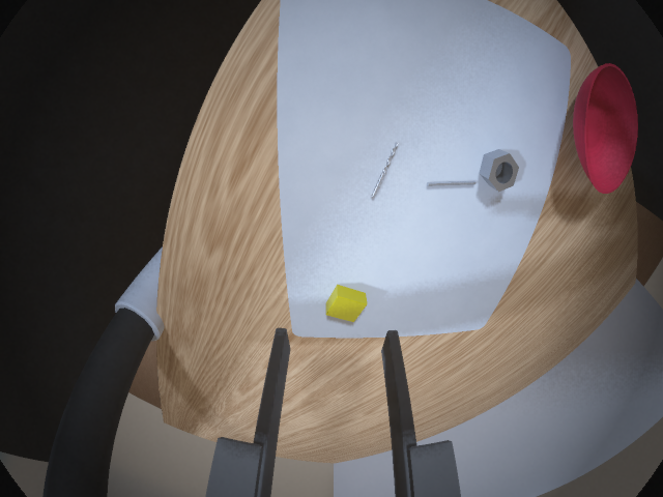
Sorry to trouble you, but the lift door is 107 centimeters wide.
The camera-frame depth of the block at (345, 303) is 25 centimeters.
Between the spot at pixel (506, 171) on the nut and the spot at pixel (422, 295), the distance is 16 centimeters.
